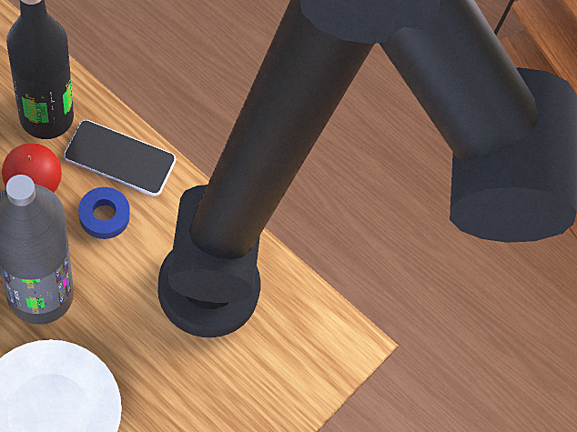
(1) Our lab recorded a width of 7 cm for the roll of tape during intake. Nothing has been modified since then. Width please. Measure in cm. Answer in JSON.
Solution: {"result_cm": 7}
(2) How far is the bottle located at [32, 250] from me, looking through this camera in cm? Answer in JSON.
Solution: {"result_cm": 135}
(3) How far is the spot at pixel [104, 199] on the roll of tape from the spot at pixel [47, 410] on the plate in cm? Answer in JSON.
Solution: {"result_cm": 31}
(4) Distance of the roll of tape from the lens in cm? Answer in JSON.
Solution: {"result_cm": 163}
